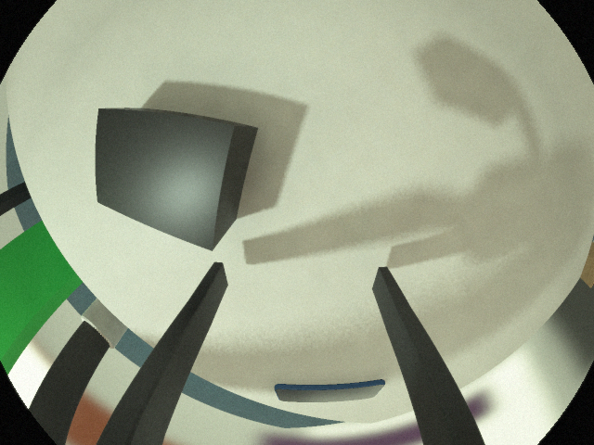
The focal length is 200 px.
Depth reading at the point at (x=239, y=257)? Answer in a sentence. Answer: The point at (x=239, y=257) sits about 12 cm away.
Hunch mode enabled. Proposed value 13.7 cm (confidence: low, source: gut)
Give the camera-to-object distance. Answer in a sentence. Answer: The point at (x=239, y=257) sits about 12 cm away.
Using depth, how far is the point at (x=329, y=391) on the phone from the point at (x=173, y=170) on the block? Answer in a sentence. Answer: I'd say 28.7 cm.
